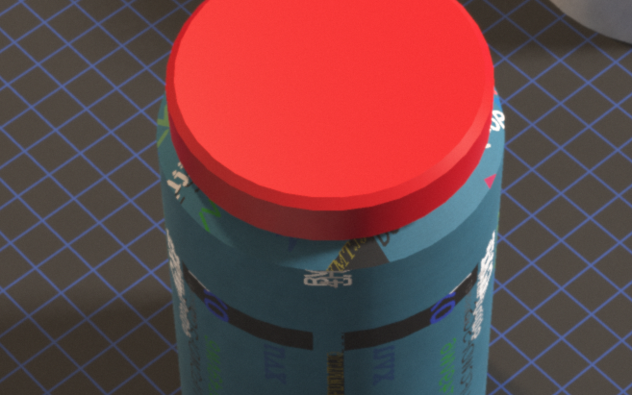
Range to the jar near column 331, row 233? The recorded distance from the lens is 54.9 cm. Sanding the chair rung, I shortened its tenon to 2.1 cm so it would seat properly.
According to the information above, 54.9 cm.
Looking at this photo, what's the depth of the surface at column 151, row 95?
Depth: 73.7 cm.
